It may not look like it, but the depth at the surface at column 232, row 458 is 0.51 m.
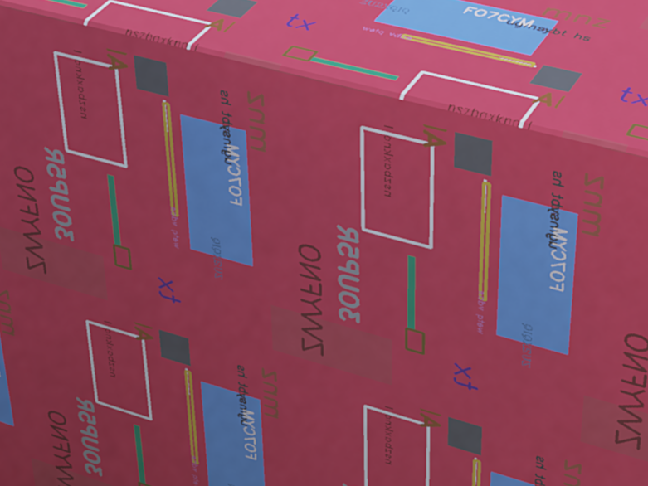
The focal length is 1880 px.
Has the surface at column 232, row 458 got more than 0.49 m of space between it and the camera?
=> yes
